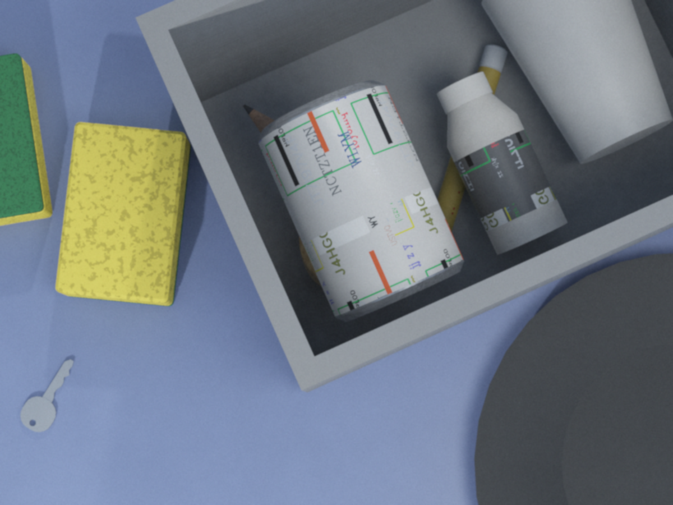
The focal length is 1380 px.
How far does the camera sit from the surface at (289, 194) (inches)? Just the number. 28.1
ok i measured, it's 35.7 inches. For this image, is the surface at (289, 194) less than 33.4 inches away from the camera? Nope.
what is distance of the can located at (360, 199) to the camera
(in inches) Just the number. 34.7
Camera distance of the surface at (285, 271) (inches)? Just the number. 41.6
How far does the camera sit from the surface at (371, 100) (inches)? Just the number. 35.2
